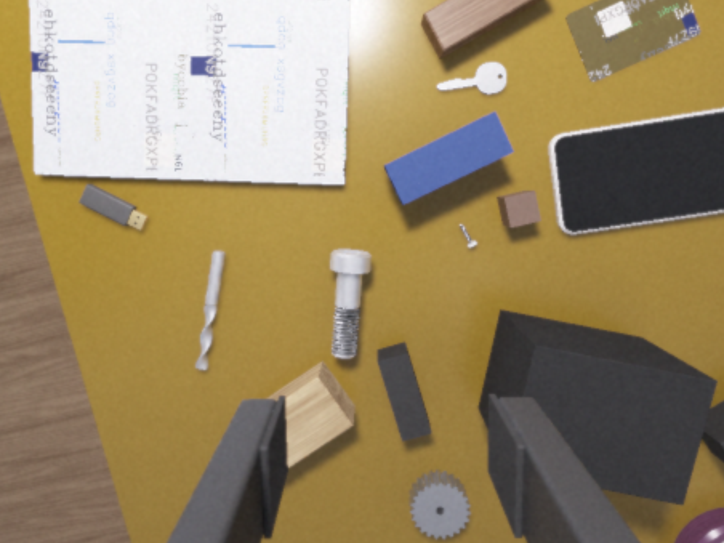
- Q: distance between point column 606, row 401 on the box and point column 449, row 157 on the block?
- 0.184 metres
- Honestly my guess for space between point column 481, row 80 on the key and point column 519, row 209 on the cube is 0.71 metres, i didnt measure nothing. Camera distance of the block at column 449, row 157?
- 0.329 metres
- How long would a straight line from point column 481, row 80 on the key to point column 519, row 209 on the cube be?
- 0.101 metres
